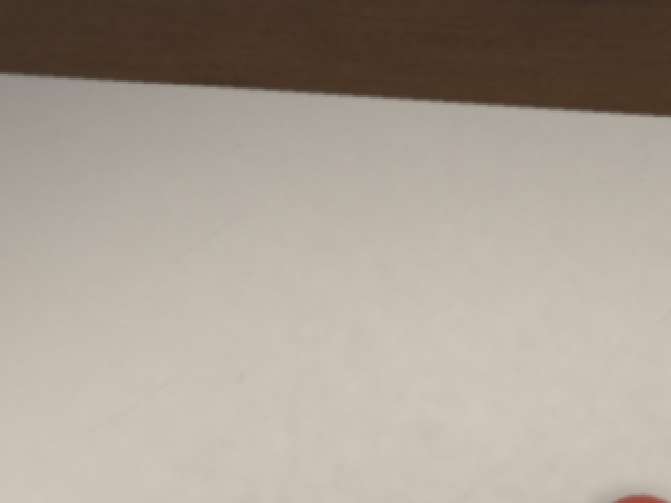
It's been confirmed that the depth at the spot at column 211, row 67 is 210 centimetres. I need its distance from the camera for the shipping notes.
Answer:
210 centimetres
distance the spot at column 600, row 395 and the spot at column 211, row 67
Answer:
around 192 centimetres
